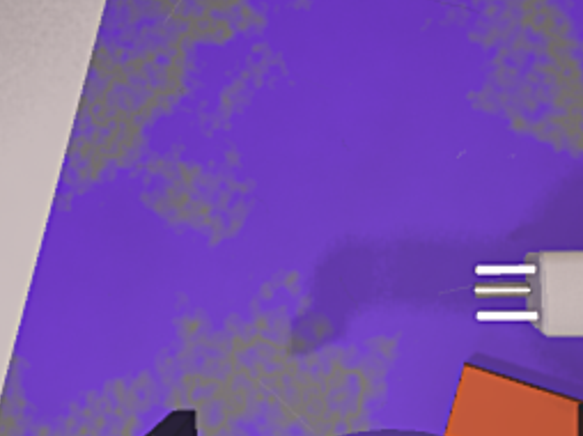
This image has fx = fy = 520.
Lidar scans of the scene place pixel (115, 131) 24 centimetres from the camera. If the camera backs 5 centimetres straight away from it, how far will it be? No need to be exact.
It works out to 29 centimetres.
